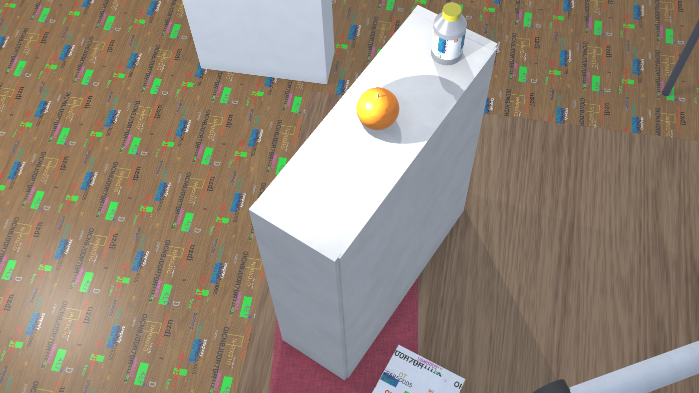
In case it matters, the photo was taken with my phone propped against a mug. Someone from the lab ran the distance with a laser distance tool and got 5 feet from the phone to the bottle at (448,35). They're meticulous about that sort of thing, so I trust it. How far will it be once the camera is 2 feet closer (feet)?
That comes to 3 feet.
